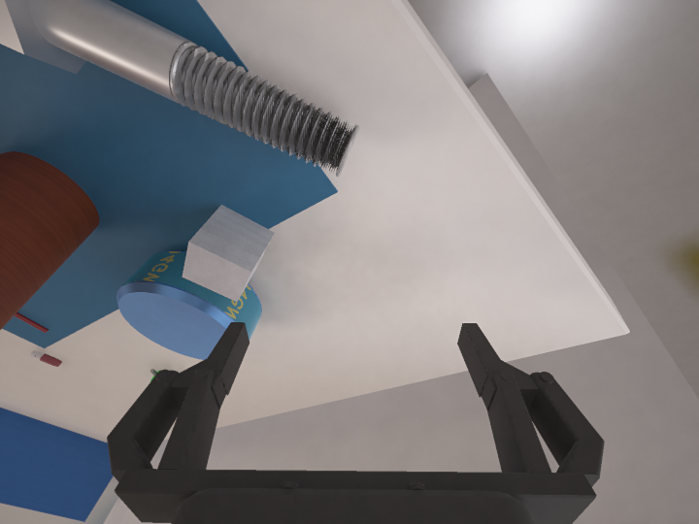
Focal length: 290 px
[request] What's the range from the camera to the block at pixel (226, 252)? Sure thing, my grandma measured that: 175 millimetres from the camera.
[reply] You said it's 175 millimetres.
